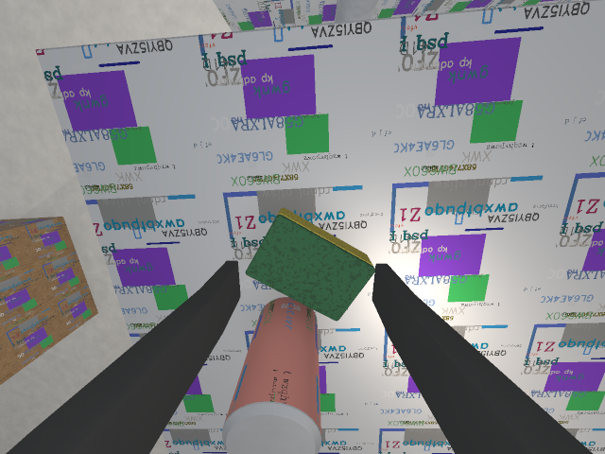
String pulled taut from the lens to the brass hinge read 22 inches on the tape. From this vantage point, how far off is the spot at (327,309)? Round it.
9 inches
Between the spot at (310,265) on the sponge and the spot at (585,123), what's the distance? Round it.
10 inches
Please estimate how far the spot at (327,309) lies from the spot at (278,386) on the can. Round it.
3 inches
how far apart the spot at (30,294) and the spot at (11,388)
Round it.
46 inches
